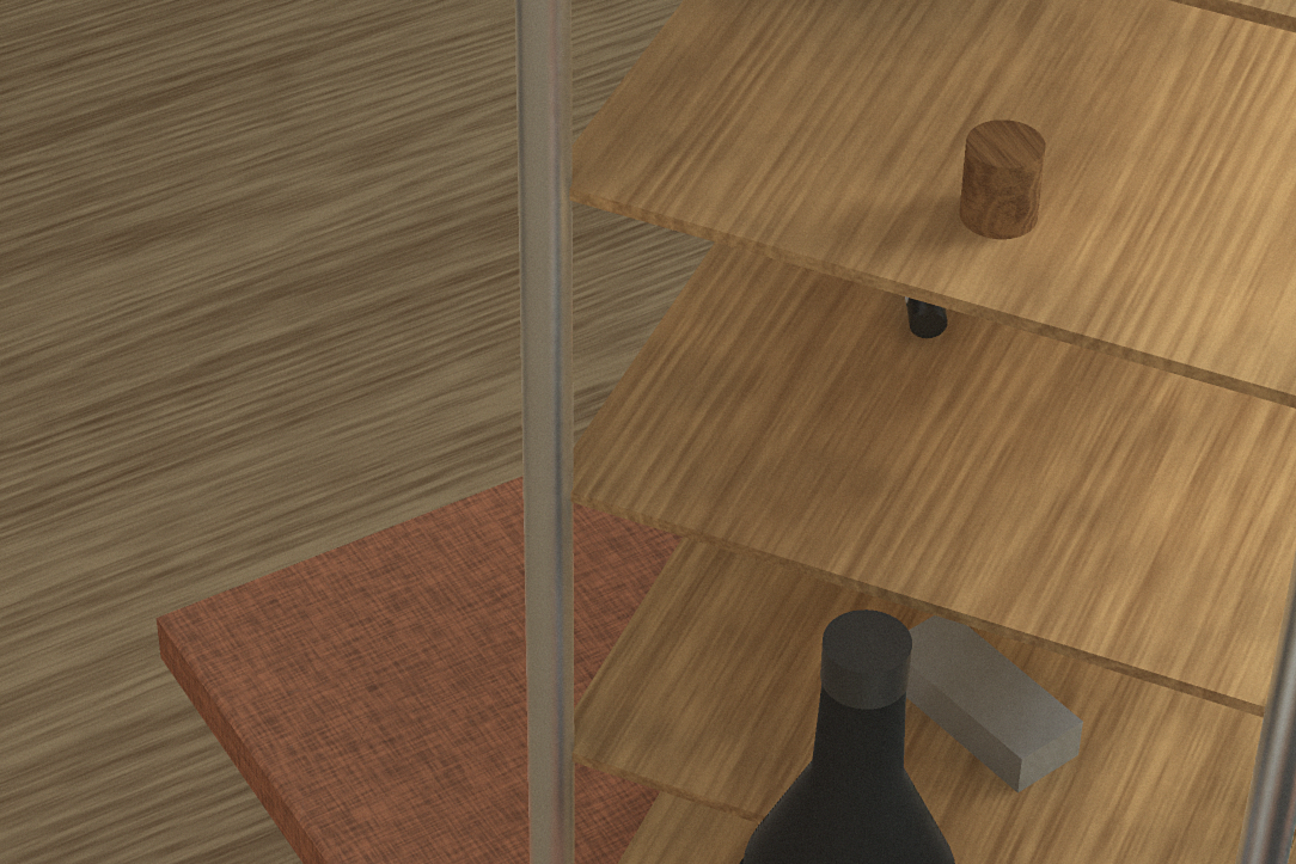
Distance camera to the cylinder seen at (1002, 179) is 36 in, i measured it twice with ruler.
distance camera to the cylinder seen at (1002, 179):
36 in
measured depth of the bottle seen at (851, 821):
38 in
